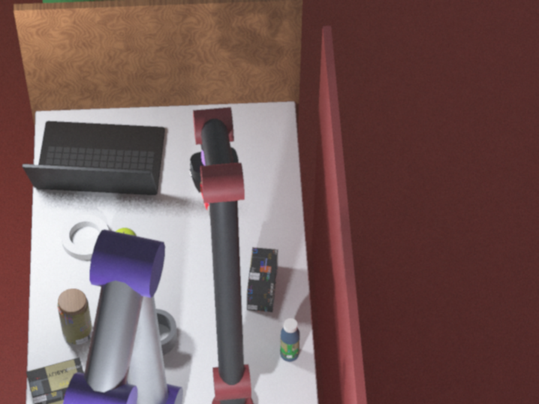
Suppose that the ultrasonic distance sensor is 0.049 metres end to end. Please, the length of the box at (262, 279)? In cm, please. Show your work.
Depth ≈ 391.8 cm
Endpoints: (258, 310), (265, 248)
Size in pixels = √((265 − 258)² + (310 − 248)²) = 62 px
Focal length ≈ 1690 px
Physical size = depth × size in pixels ÷ focal length = 391.8 × 62 ÷ 1690 = 14.4 cm
